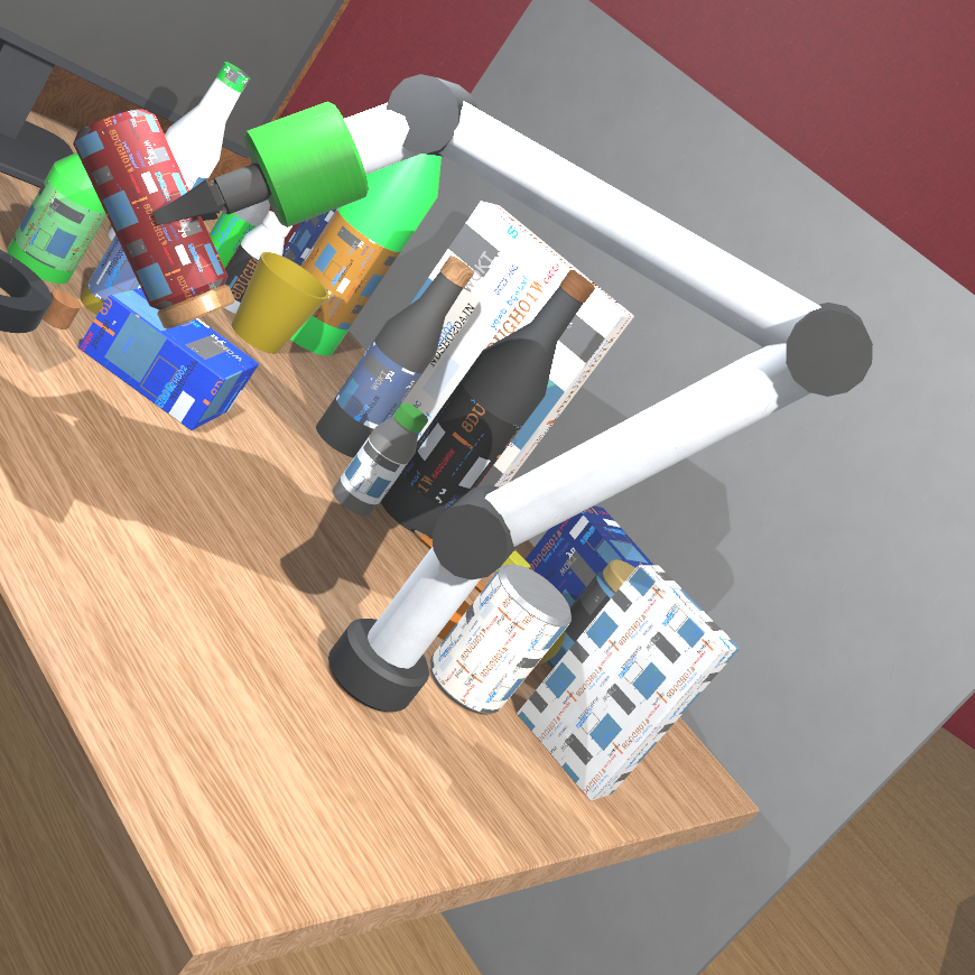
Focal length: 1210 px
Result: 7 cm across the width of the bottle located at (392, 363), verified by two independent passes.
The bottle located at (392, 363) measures 7 cm across.
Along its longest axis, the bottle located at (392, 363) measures 28 cm.
